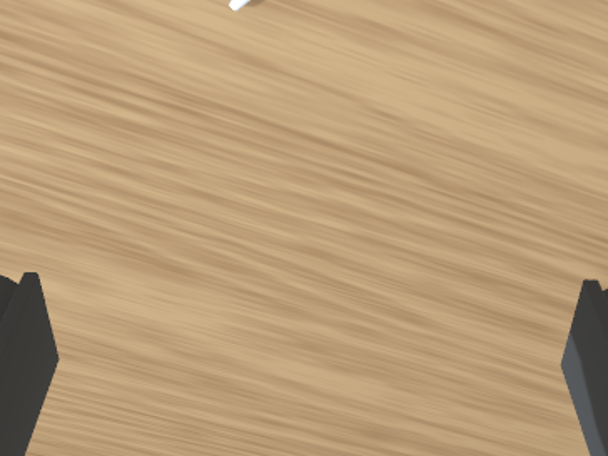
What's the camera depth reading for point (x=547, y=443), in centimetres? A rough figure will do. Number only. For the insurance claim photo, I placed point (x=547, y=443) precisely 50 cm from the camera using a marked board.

50

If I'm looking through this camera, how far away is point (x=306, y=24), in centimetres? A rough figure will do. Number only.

33

